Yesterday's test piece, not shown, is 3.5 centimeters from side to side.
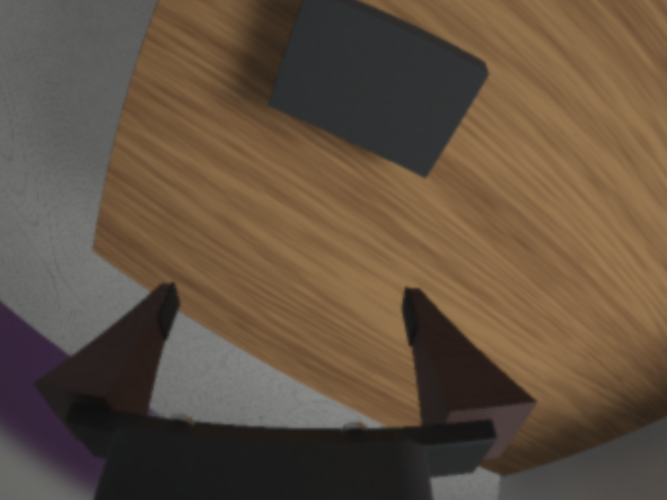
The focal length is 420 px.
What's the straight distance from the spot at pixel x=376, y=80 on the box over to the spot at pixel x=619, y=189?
about 24.9 centimeters
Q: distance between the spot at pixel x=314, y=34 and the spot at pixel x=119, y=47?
about 148.6 centimeters
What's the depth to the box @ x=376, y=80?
about 28.6 centimeters
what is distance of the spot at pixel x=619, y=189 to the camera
about 32.3 centimeters
